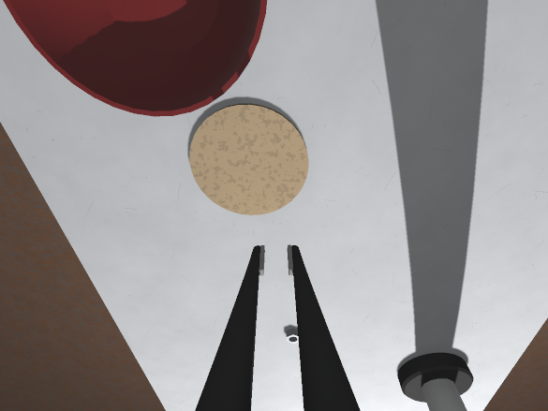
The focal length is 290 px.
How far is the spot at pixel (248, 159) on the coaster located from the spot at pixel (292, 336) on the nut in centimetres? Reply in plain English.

The distance is about 22 centimetres.

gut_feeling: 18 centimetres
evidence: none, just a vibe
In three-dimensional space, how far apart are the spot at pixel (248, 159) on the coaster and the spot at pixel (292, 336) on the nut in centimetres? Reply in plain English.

22 centimetres

